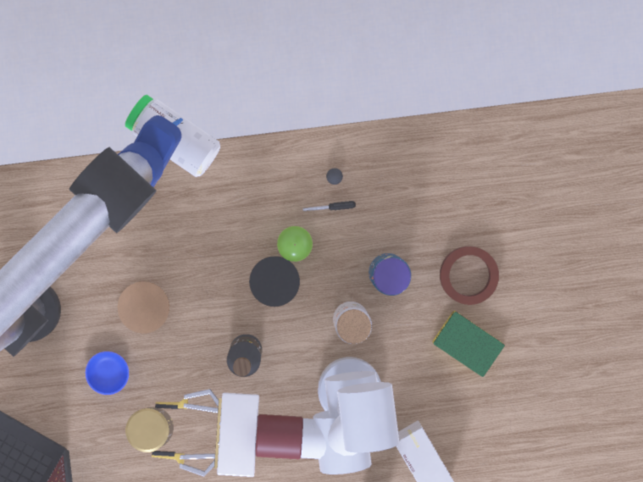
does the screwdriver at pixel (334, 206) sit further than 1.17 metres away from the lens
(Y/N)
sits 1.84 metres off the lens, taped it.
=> Y
